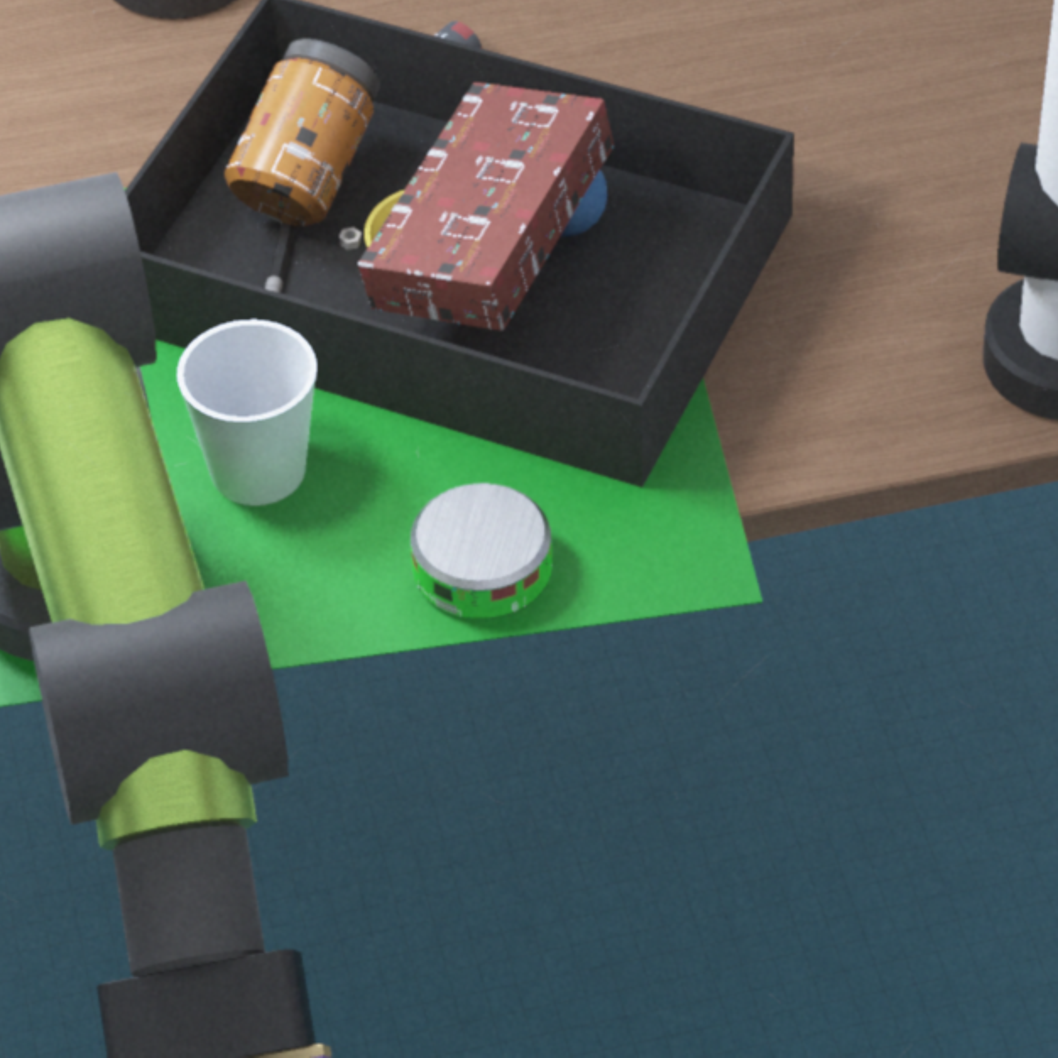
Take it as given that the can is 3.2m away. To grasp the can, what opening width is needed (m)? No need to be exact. 0.1
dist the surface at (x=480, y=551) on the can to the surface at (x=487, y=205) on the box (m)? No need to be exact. 0.3
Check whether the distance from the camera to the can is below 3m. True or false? false
